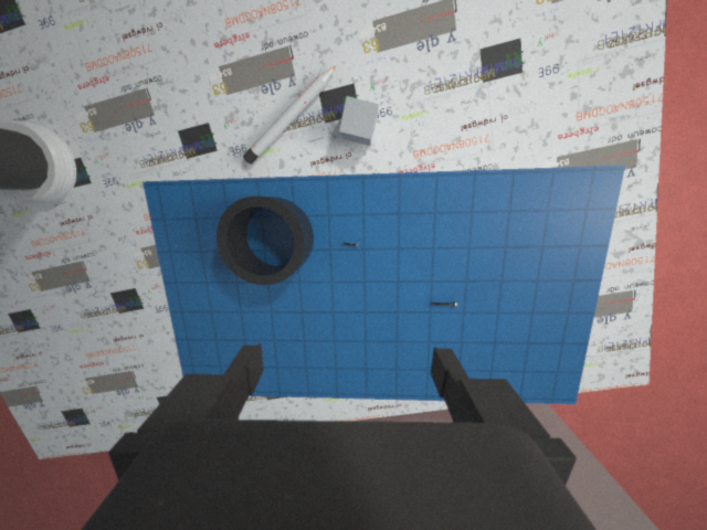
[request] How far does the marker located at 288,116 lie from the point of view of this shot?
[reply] 283 millimeters
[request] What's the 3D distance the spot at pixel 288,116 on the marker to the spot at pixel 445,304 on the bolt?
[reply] 289 millimeters
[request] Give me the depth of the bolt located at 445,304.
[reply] 329 millimeters
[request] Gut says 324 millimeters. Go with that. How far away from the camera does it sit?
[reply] 329 millimeters
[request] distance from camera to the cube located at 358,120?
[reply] 261 millimeters
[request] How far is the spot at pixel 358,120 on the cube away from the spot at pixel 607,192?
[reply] 291 millimeters
